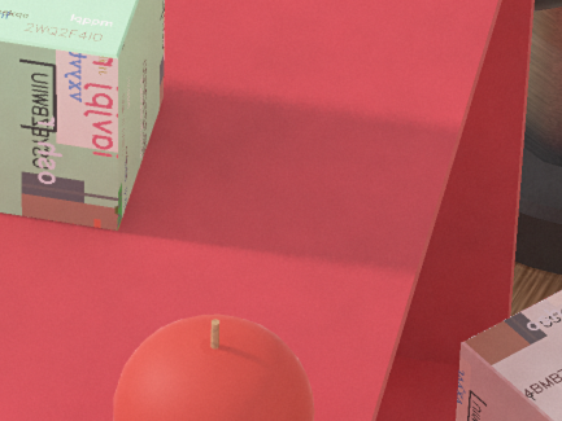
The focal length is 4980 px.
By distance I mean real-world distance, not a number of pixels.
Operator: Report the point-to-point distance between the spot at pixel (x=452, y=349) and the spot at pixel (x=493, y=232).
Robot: 0.2 ft
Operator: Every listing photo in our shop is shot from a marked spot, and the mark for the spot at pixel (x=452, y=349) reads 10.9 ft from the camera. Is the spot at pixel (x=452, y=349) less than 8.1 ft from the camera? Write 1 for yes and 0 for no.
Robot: 0
